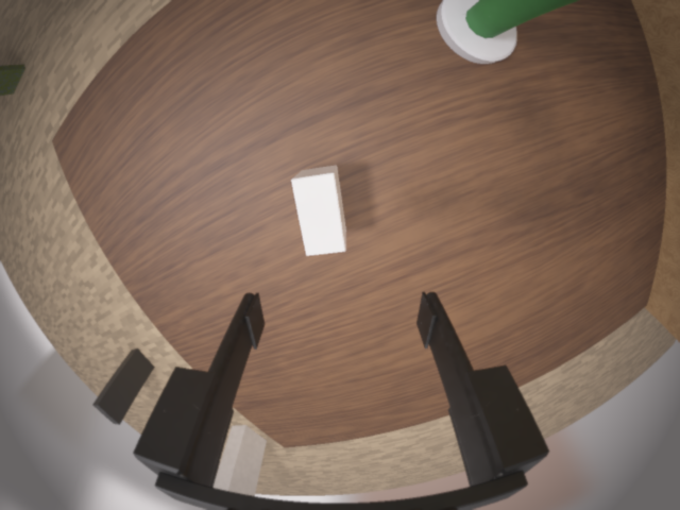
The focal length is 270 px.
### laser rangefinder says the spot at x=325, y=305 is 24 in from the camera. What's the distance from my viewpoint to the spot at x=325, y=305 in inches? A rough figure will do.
24 in

